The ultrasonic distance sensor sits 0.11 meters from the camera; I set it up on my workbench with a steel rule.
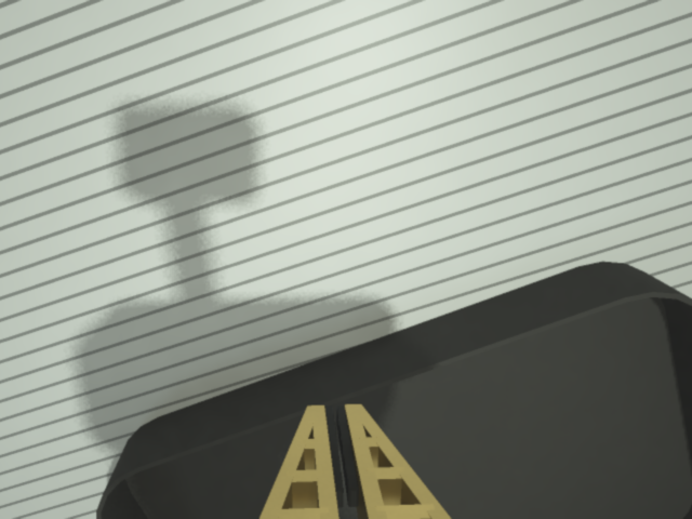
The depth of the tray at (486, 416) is 0.283 meters.
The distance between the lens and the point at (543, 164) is 0.243 meters.
